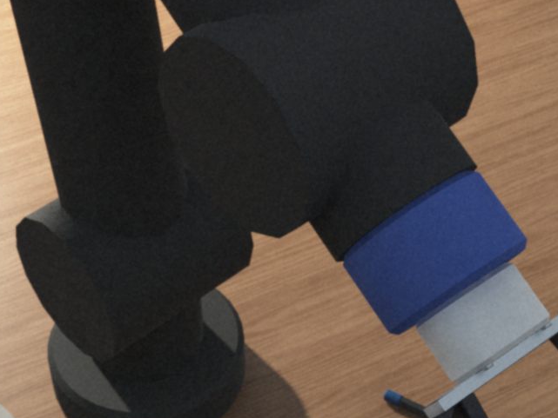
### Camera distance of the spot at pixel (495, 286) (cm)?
Maybe 53.9 centimetres.

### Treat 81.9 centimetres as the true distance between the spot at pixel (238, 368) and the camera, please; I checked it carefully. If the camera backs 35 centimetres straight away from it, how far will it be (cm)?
That comes to 116.9 centimetres.

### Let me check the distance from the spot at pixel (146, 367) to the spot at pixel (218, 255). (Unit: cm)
It comes to 9.3 centimetres.

